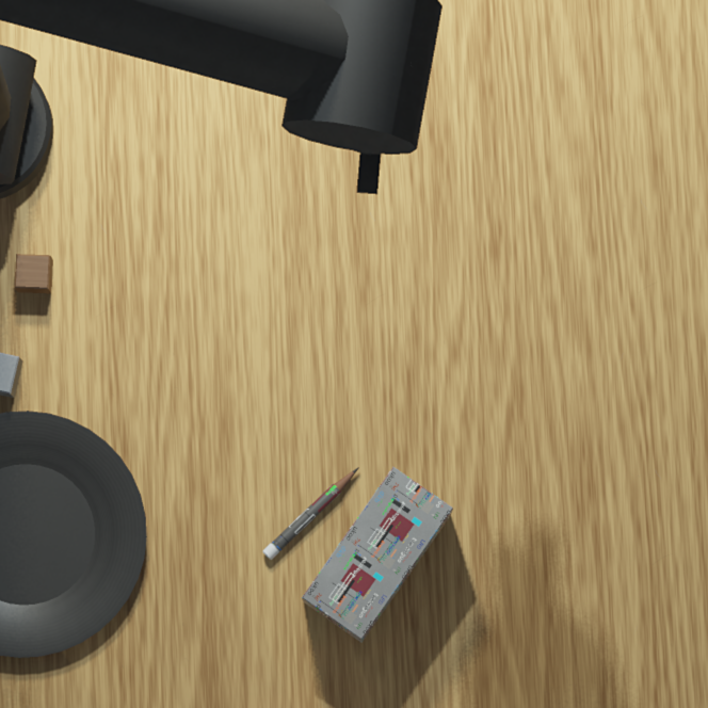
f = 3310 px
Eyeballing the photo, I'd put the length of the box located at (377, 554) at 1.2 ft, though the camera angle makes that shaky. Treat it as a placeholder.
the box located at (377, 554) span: 0.5 ft
